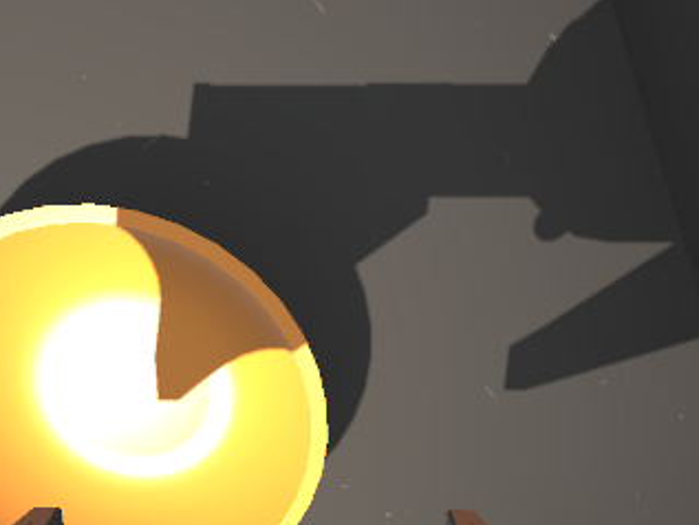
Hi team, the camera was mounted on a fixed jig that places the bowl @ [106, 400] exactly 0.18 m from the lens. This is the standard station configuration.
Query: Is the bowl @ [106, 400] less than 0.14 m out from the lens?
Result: No
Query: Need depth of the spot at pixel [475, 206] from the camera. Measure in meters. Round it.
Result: 0.18
